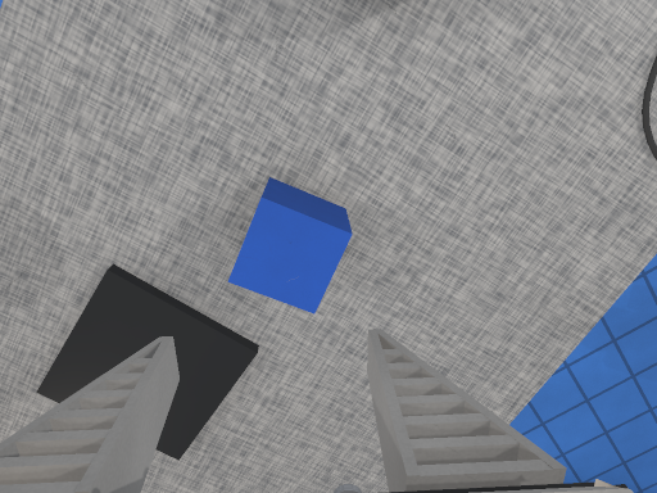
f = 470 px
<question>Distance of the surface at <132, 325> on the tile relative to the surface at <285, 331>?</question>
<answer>3.7 in</answer>
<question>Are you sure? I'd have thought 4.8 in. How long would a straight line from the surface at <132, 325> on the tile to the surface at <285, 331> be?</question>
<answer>3.7 in</answer>
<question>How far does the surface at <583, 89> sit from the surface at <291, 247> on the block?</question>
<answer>7.1 in</answer>
